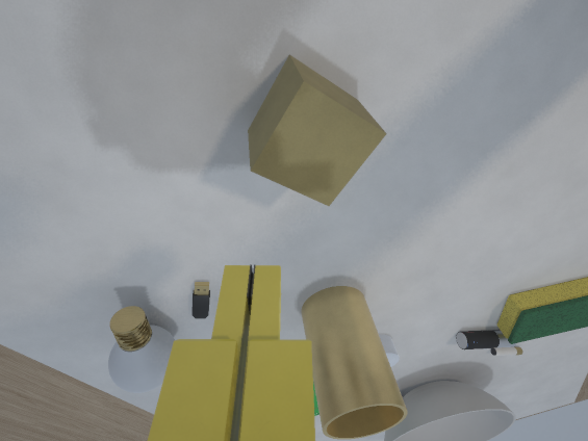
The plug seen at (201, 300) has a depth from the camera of 283 millimetres.
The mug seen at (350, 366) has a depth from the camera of 248 millimetres.
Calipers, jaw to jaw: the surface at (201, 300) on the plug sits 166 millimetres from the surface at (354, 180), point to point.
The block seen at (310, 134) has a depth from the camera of 154 millimetres.
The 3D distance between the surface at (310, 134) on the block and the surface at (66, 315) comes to 272 millimetres.
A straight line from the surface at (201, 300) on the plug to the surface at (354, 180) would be 166 millimetres long.
